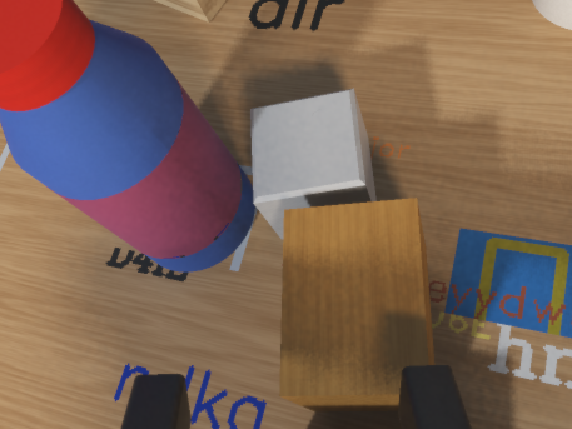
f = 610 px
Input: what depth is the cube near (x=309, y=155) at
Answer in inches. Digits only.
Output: 7.3
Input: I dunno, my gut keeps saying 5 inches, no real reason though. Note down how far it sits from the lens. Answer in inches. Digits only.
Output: 7.3
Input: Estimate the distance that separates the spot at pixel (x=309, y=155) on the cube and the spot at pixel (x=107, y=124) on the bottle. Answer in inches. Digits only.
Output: 2.5
